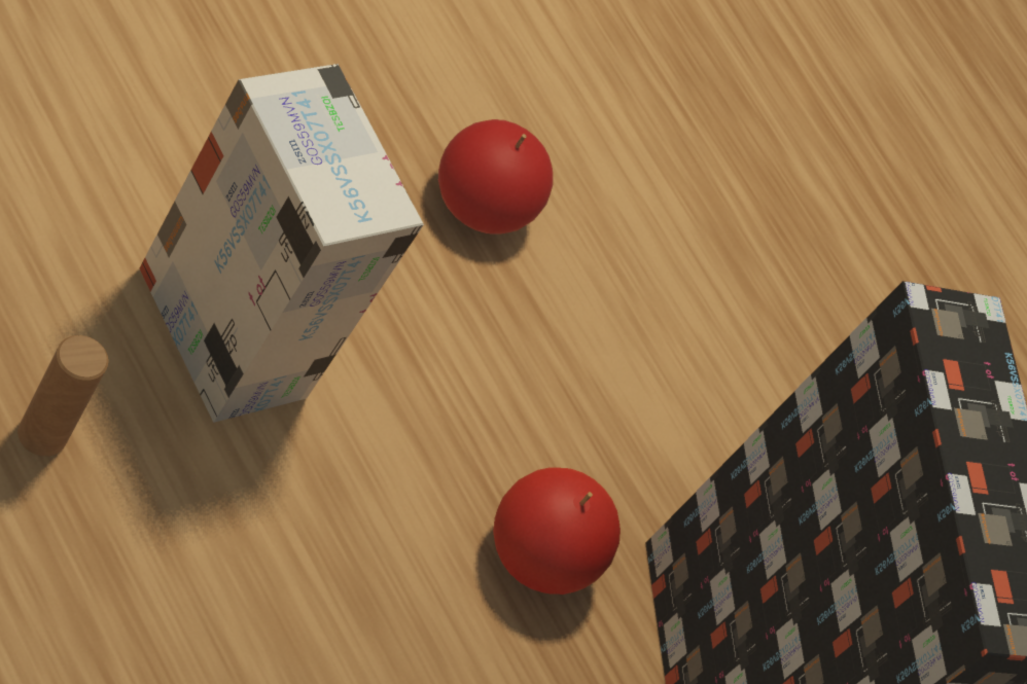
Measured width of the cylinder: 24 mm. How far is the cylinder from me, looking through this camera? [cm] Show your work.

True span ≈ 2.4 cm (given)
Endpoints: (39, 384), (84, 406)
Span in pixels = √((84 - 39)² + (406 - 384)²) = 50 px
Focal length ≈ 2330 px
Depth = focal length · true span / span in pixels = 2330 · 2.4 / 50 = 111.8 cm
